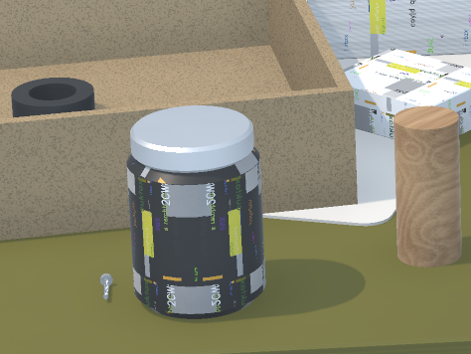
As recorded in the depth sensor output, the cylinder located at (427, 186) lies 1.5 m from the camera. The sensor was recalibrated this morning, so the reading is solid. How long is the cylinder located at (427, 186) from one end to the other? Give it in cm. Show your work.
Depth = 150.0 cm (as stated)
Opposite edges: (425, 106), (430, 266)
Size in the image = sqrt((430 - 425)^2 + (266 - 106)^2) = 160 px
Focal length ≈ 3090 px
Actual size = depth * size in the image / focal length = 150.0 * 160 / 3090 = 7.8 cm
